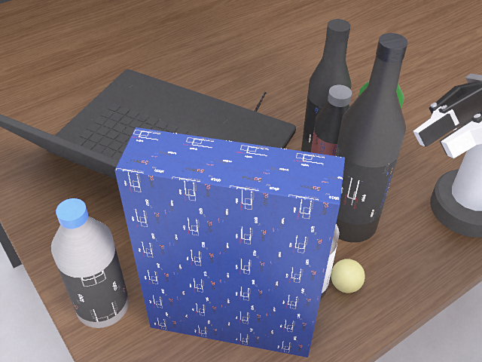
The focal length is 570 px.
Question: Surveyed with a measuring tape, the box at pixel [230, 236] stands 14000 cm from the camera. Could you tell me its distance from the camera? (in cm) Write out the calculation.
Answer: 14000 cm can't be right, so I'll go by the picture.
Real size ≈ 19.5 cm
Edge pixels: (128, 228), (328, 257)
Size in the image = sqrt((328 - 128)^2 + (257 - 228)^2) = 202 px
Distance from the camera = focal length * real size / size in the image = 570 * 19.5 / 202 = 55.0 cm
